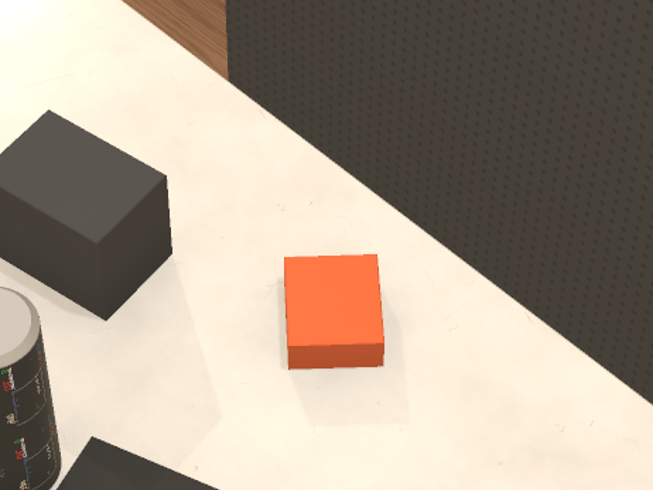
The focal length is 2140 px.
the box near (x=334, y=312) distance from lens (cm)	121.4
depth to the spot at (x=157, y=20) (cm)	244
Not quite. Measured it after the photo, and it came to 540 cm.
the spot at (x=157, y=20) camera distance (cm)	540
